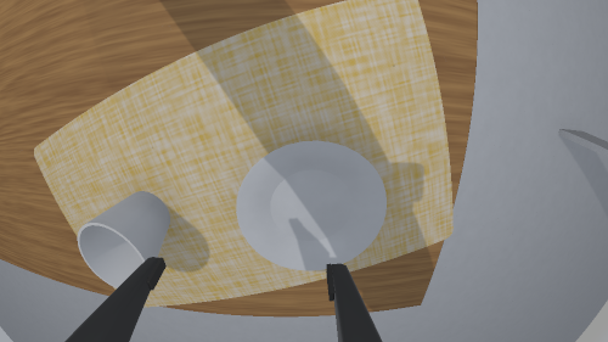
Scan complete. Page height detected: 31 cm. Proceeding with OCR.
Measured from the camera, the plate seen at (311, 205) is 29.4 cm away.
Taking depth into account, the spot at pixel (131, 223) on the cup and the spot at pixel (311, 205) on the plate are 18.5 cm apart.
